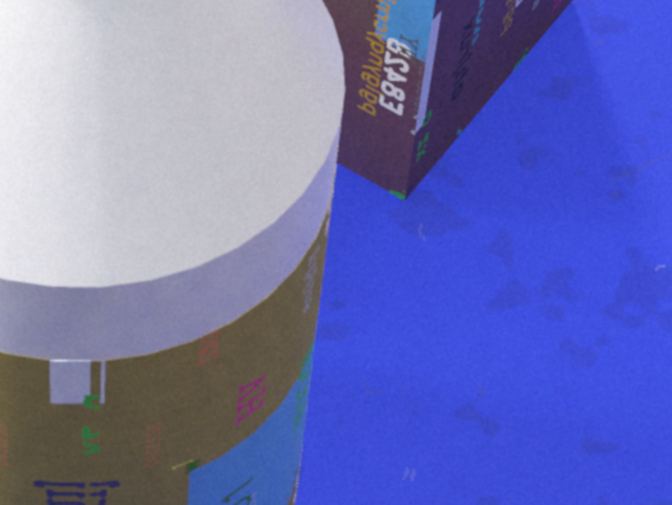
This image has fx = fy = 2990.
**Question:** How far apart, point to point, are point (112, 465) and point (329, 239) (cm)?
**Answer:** 11.6

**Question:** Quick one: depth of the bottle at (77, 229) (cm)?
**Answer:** 34.5

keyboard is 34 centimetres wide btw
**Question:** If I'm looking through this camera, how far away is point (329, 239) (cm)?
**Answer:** 48.8

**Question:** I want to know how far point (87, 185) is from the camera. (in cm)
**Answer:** 34.3

